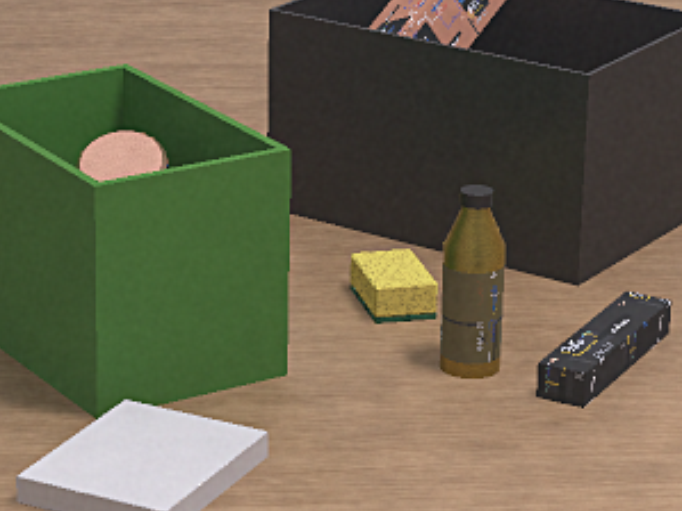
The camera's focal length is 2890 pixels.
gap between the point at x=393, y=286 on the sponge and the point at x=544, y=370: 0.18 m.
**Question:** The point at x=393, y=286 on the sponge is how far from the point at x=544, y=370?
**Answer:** 0.18 m

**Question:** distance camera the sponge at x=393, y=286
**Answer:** 2.25 m

